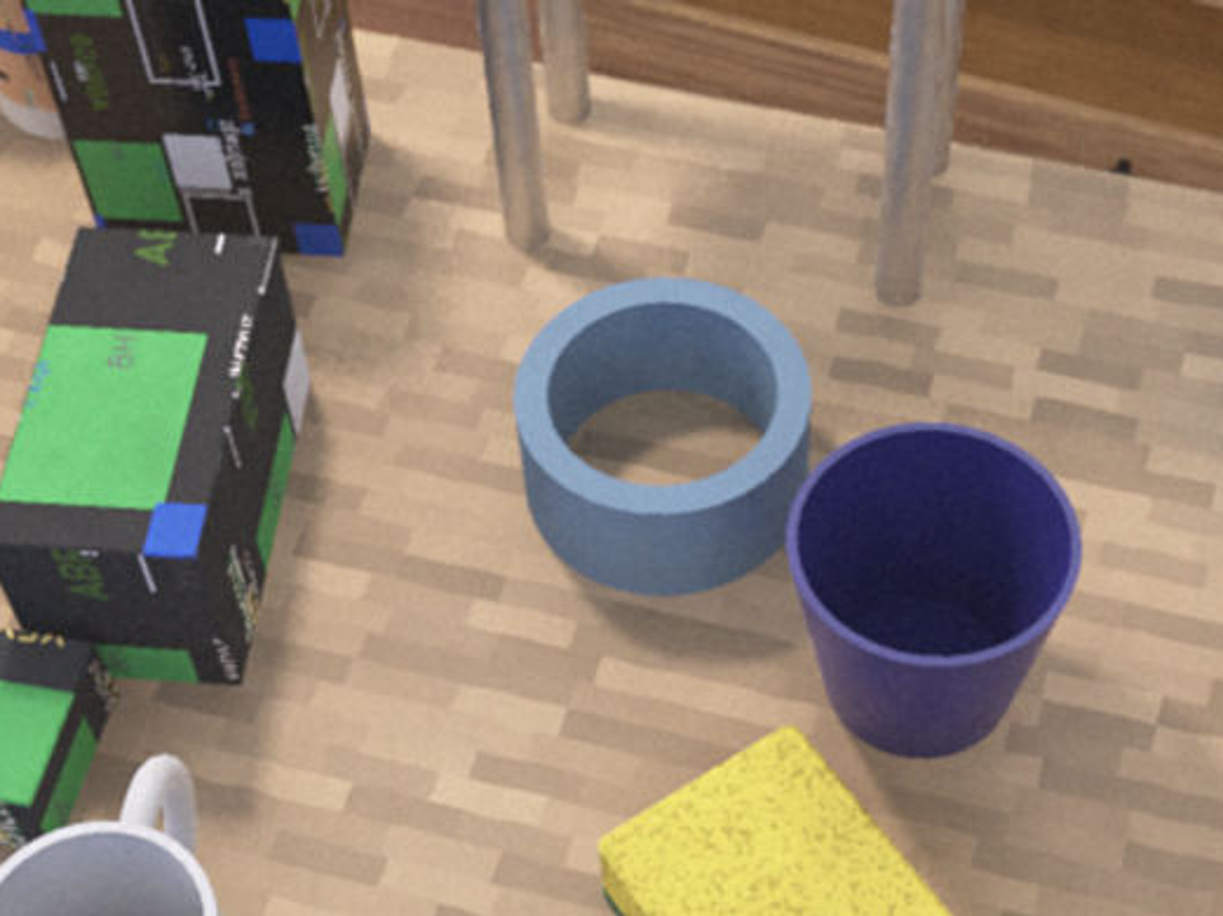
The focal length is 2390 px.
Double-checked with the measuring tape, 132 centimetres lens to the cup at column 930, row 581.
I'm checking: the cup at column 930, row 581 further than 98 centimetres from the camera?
Yes.
